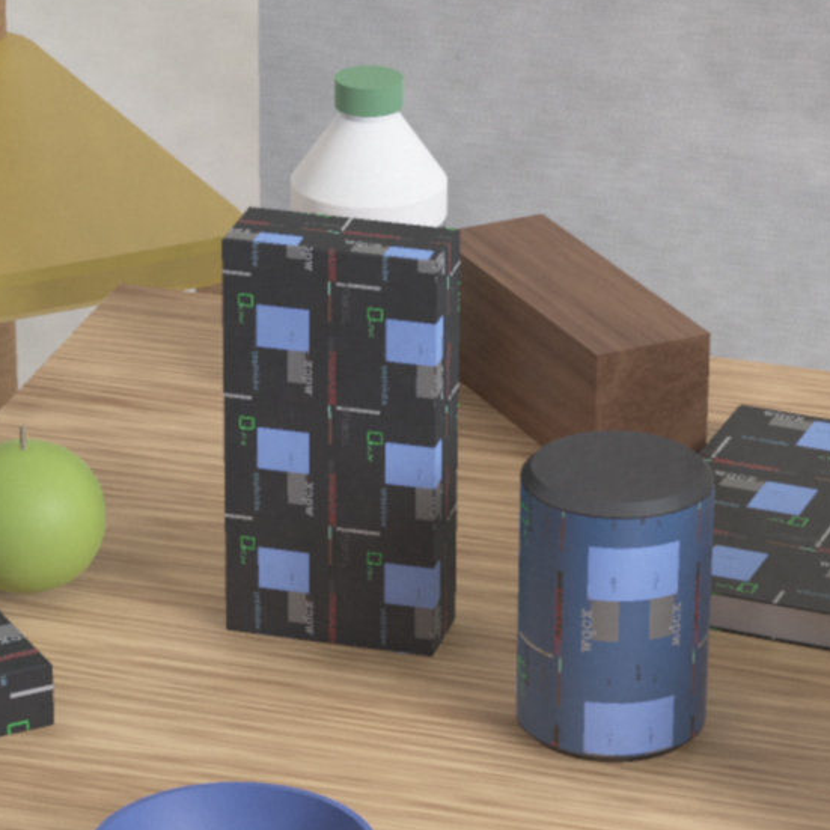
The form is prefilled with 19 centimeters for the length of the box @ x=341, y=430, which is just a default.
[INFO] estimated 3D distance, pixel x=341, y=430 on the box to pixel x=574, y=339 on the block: 20 centimeters.
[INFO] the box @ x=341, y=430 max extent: 18 centimeters.
